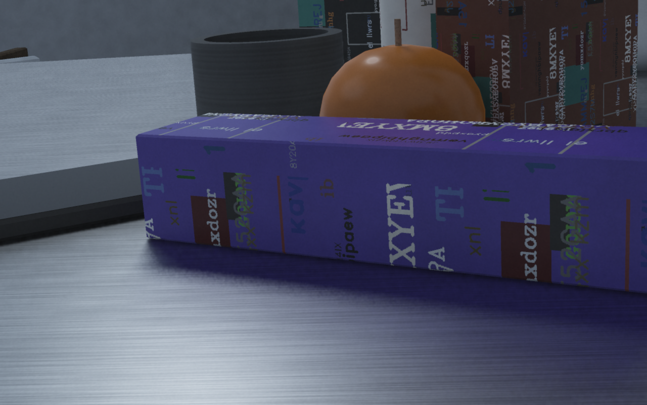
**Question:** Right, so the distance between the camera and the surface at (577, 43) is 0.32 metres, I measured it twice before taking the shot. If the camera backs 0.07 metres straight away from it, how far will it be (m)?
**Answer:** 0.39

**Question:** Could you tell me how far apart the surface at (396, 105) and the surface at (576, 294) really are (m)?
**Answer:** 0.08

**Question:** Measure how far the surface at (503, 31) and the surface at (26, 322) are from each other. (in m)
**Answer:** 0.16

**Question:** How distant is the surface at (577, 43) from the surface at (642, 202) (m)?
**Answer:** 0.12

